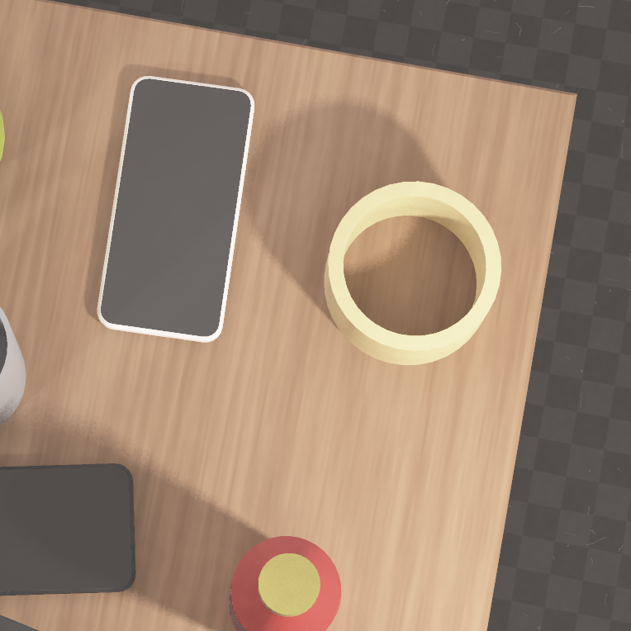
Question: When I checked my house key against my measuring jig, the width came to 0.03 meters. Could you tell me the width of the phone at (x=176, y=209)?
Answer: 0.07 meters or so.

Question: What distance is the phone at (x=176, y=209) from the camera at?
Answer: Maybe 1.42 meters.

